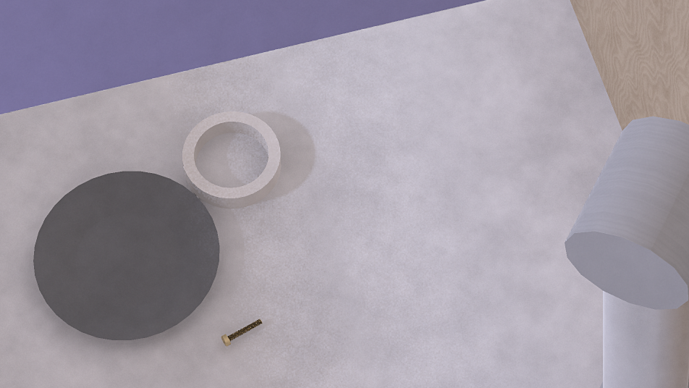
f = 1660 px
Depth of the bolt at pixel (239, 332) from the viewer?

~1619 mm.

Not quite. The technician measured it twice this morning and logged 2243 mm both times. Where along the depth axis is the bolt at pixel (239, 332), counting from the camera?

2243 mm.

